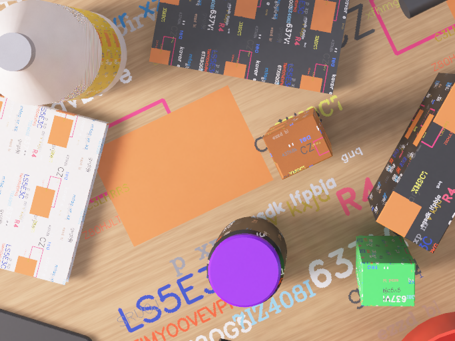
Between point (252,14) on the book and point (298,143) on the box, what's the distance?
20.5 cm

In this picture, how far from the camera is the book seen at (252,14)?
131.6 cm

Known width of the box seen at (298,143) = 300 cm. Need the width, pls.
That 300 cm doesn't fit this picture. I'd estimate 5.2 cm.

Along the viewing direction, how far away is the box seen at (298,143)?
115.9 cm

